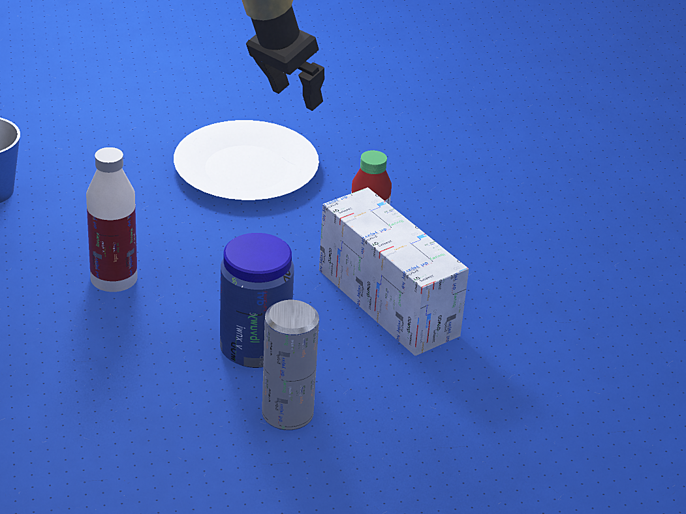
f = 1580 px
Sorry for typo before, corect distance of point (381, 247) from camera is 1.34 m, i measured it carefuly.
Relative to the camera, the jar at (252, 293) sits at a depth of 1.27 m.
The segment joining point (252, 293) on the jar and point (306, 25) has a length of 0.61 m.
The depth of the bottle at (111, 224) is 1.35 m.
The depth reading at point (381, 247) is 1.34 m.
